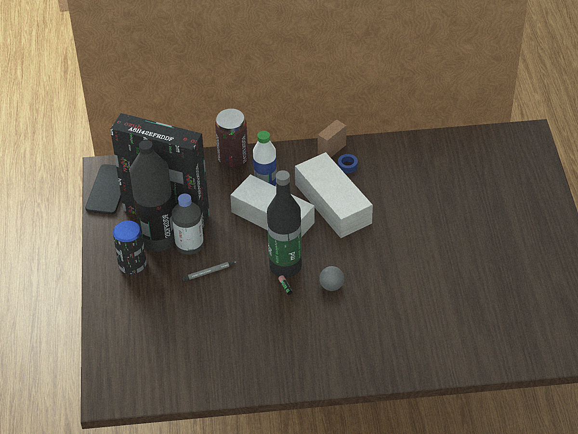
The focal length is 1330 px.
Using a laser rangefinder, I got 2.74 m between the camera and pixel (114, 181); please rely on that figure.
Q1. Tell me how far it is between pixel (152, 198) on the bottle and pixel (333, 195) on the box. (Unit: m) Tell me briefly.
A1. 0.37 m

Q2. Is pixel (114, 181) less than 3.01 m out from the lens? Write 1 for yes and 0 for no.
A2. 1

